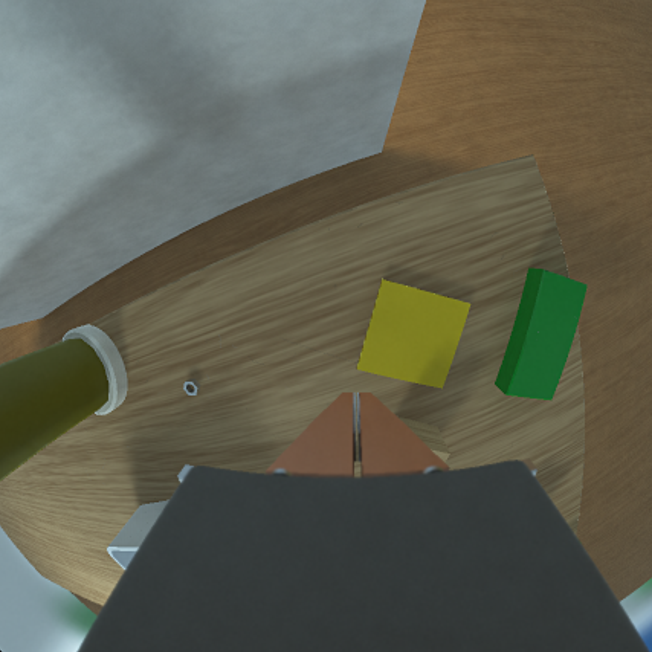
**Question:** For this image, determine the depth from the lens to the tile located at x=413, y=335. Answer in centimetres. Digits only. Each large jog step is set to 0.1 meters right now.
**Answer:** 22.4

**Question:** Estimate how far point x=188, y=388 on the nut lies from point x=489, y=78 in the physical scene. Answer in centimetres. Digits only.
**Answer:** 116.5

